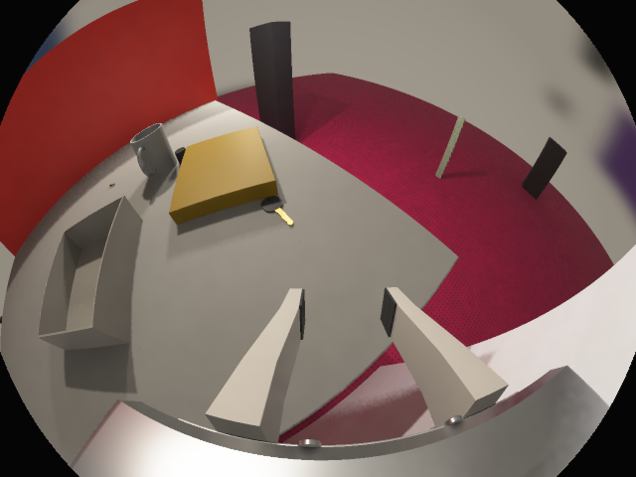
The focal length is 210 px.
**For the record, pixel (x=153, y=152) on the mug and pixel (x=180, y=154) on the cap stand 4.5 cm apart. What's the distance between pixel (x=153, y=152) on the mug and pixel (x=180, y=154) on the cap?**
4.5 cm

